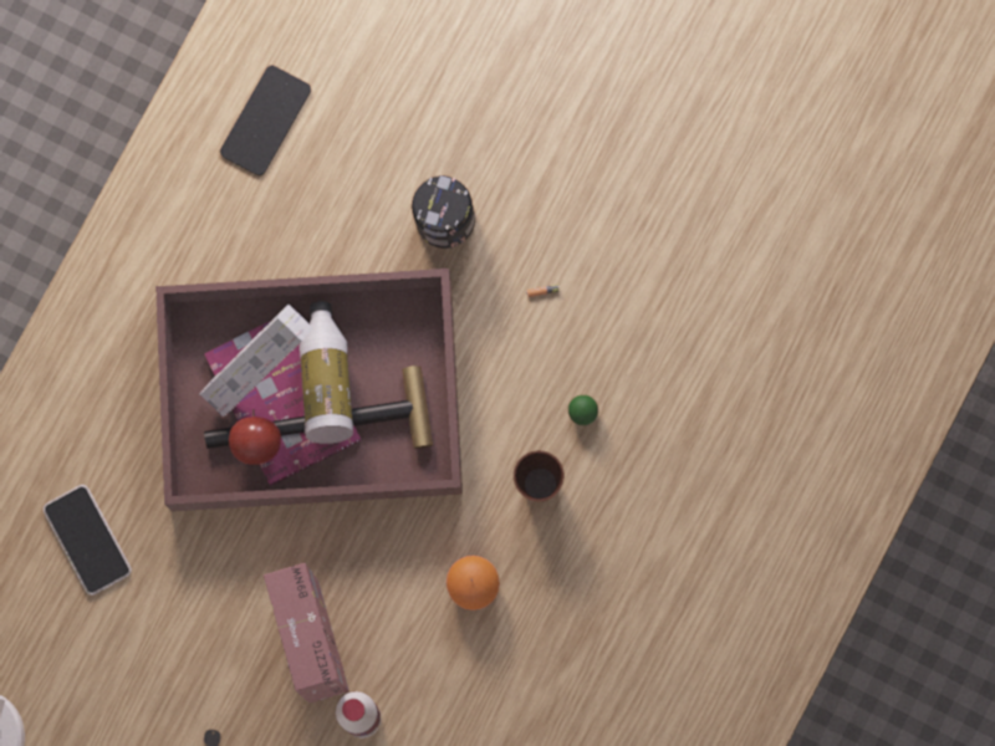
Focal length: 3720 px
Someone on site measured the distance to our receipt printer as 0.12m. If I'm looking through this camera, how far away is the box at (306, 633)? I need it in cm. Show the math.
Physical size ≈ 6.7 cm
Endpoints: (281, 640), (330, 626)
Apparent size = √((330 − 281)² + (640 − 626)²) = 51 px
Distance = focal length × physical size / apparent size = 3720 × 6.7 / 51 = 488.7 cm
